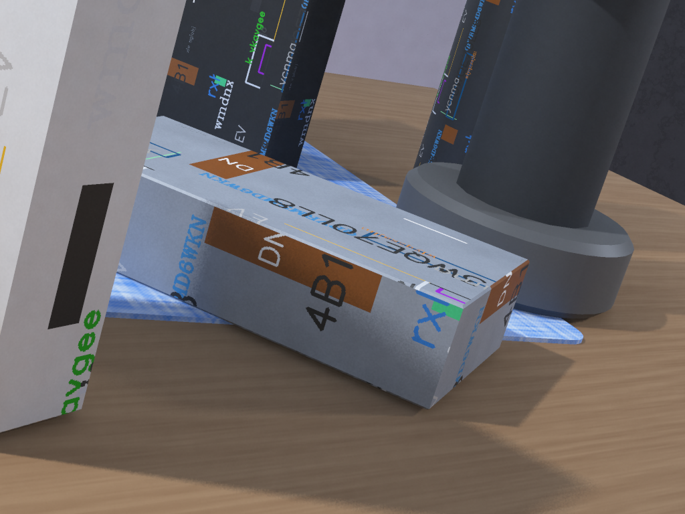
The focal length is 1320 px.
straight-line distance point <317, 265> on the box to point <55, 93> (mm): 151
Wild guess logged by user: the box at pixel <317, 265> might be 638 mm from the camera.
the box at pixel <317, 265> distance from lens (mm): 434
